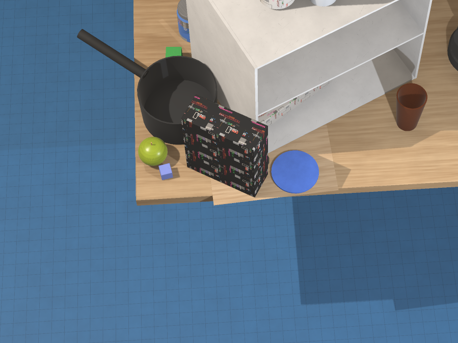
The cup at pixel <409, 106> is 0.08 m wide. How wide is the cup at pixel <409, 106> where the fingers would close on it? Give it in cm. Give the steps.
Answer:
Actual size = 8.0 cm (from the question)
No estimate is needed, so the answer is 8.0 cm.
